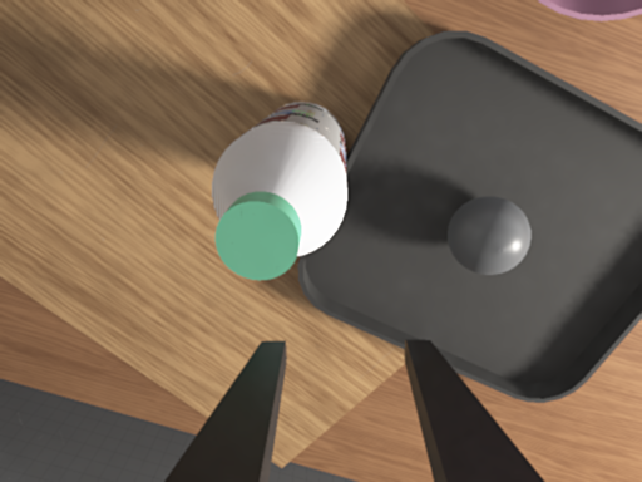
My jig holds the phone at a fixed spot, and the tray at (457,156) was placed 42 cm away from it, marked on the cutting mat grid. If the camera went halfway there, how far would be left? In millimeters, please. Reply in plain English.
It works out to 210 millimeters.
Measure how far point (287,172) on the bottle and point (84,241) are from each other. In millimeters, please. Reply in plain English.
I get 333 millimeters.
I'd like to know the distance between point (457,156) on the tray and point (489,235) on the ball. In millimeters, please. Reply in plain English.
I get 86 millimeters.
